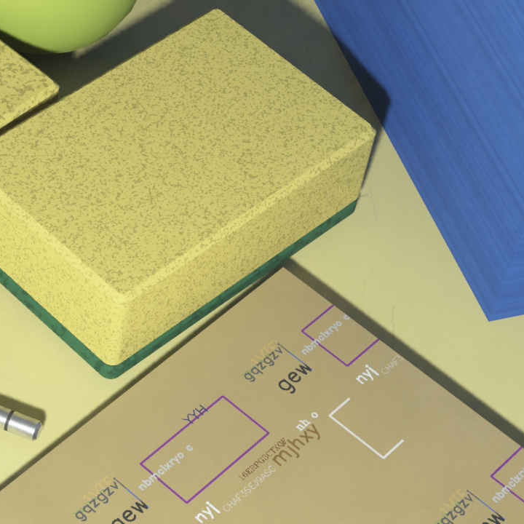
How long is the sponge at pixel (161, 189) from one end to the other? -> about 12 centimetres
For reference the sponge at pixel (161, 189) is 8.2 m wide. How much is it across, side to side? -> It looks closer to 8.2 centimetres, so I'd double-check that 8.2 m.
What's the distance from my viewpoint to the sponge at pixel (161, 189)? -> about 59.2 centimetres
